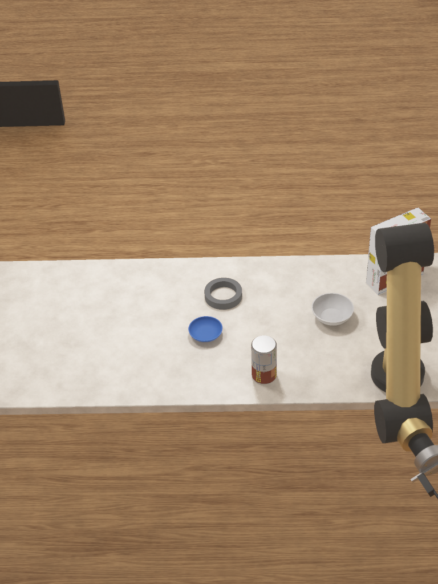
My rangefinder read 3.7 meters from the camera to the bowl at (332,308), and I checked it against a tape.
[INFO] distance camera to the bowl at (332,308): 3.7 meters.
